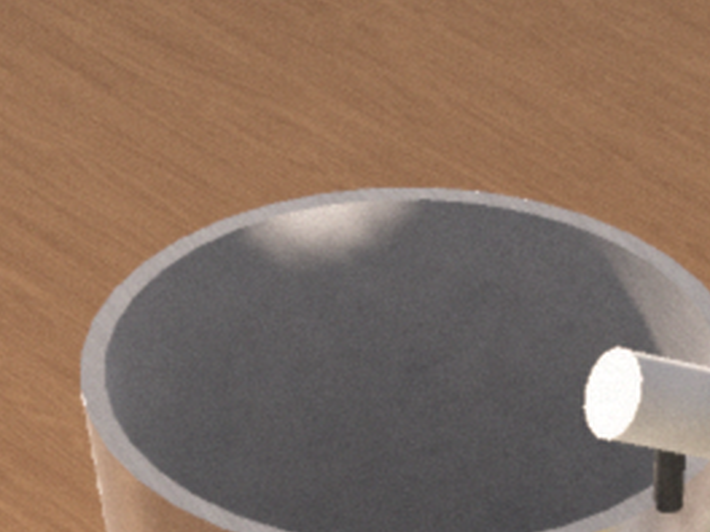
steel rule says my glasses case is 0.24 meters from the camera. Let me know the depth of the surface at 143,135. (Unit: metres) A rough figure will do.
approximately 2.85 meters
